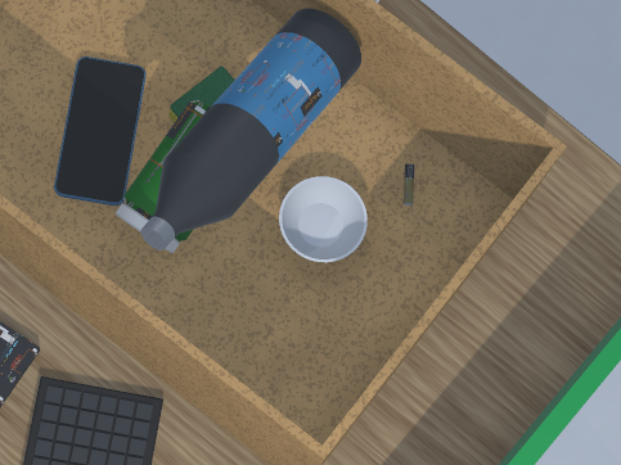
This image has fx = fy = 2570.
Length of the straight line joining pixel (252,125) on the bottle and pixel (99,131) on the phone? 0.25 m
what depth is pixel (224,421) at 2.65 m
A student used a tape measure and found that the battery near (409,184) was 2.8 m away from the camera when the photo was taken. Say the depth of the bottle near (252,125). 2.59 m
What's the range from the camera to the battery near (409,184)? 2.8 m
